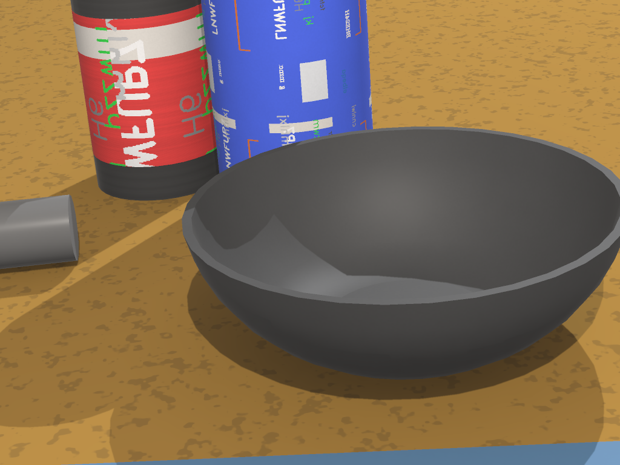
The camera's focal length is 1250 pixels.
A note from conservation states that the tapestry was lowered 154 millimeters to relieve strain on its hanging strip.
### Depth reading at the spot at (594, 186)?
About 398 millimeters

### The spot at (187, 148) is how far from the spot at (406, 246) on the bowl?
About 119 millimeters

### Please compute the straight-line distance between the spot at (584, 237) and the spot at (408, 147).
About 77 millimeters

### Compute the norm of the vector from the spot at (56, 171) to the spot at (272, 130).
About 134 millimeters

